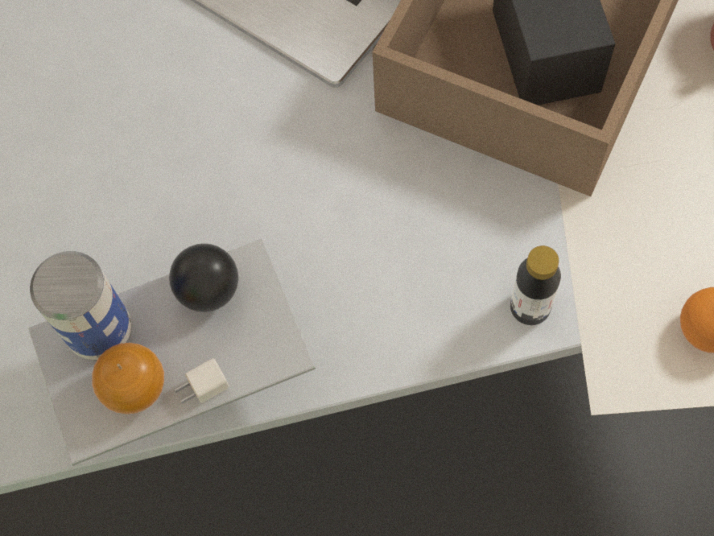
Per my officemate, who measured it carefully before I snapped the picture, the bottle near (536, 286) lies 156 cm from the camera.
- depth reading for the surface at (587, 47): 169.5 cm
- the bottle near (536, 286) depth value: 156 cm
